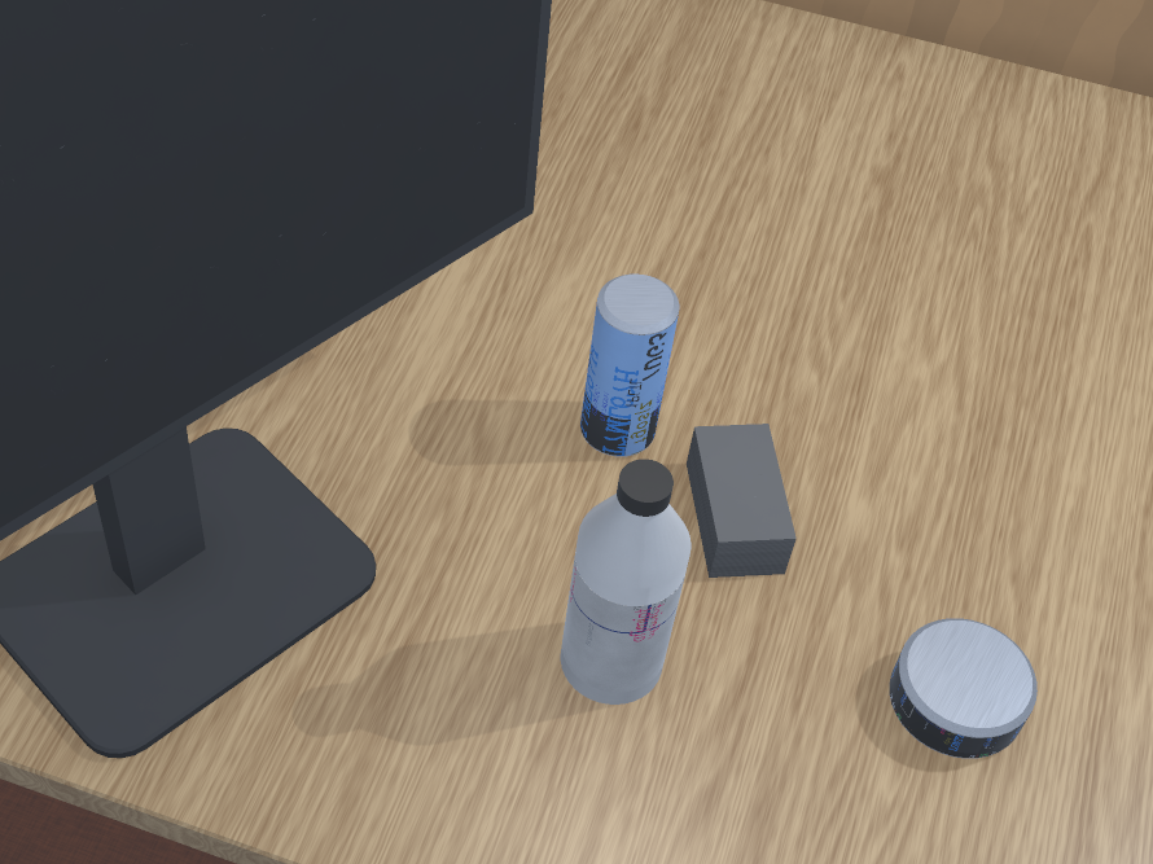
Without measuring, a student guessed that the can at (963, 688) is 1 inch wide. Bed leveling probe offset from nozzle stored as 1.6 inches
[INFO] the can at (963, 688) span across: 3.3 inches
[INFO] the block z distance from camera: 43.3 inches
